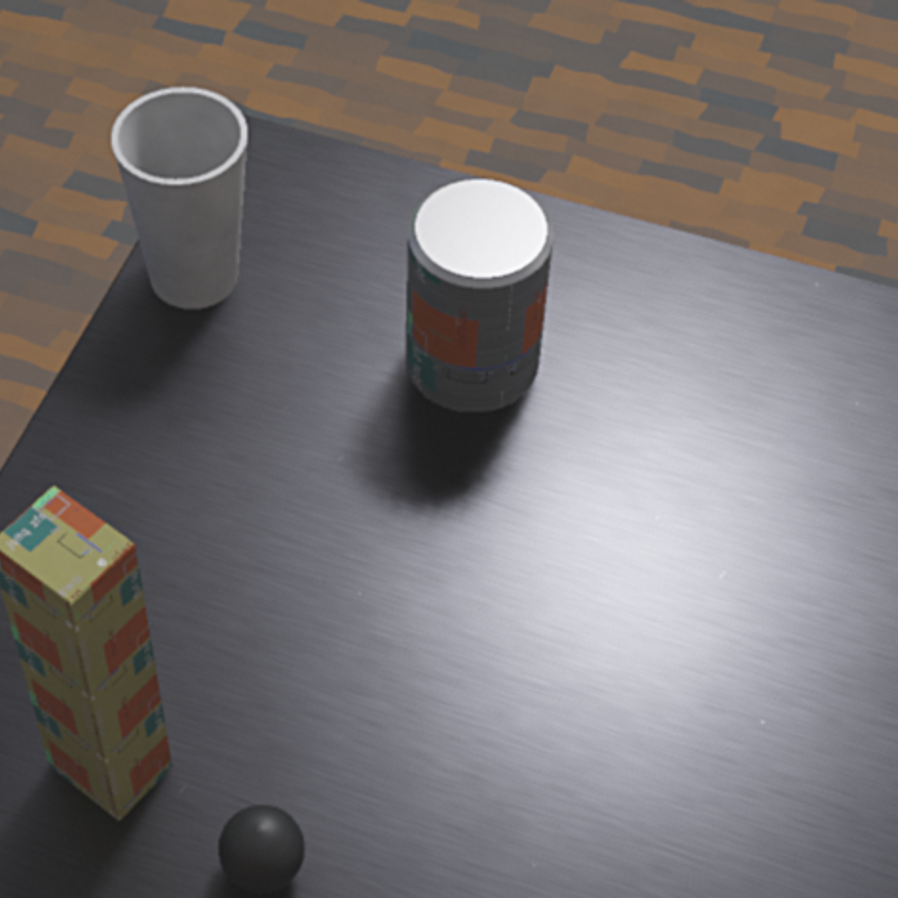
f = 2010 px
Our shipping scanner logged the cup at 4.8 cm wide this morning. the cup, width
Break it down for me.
True size ≈ 4.8 cm (your figure)
No estimate is needed, so the answer is 4.8 cm.
